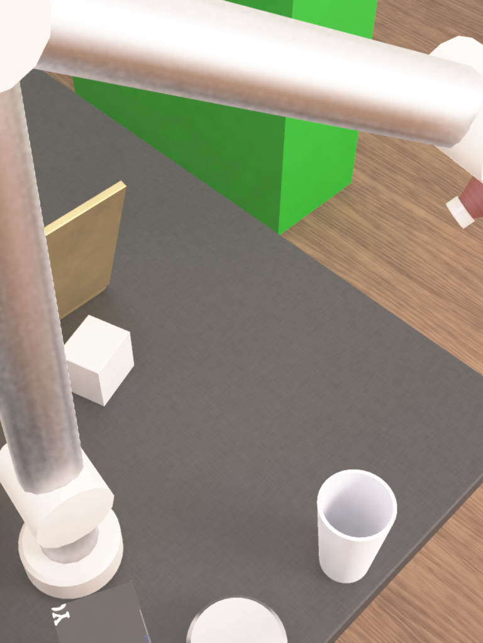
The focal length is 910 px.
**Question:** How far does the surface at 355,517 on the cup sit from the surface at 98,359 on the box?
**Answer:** ~29.7 cm

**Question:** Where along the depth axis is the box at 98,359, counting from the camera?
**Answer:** ~91 cm

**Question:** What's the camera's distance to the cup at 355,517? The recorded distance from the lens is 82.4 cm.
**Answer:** 82.4 cm

